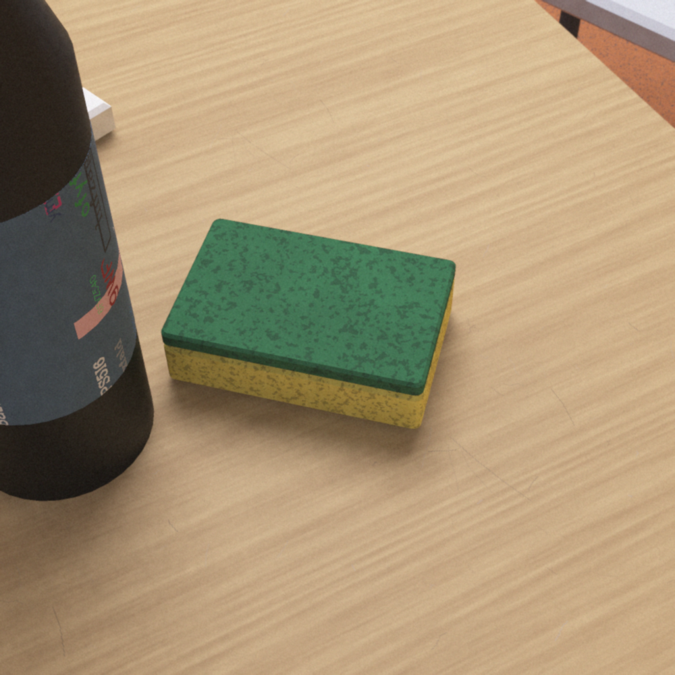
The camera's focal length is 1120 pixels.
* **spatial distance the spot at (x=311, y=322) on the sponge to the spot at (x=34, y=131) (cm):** 13
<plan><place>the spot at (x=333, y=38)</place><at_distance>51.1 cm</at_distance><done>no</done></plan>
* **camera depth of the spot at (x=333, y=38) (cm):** 49.5
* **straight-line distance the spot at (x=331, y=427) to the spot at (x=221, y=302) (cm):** 5.4
